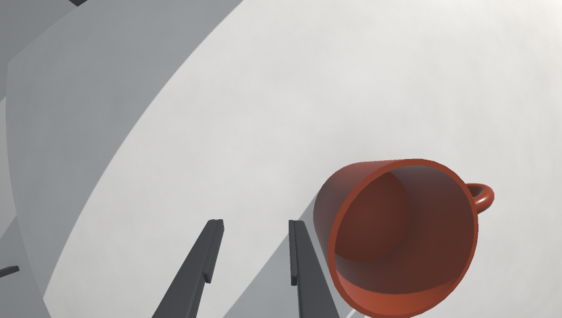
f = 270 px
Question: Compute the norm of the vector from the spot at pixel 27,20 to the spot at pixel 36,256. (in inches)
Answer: 67.6 in

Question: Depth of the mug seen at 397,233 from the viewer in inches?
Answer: 7.4 in

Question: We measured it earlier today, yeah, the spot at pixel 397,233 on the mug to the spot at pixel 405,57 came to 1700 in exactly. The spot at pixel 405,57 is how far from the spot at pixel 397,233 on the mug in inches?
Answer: Roughly 5.6 in. The 1700 in figure must have the wrong number or unit.

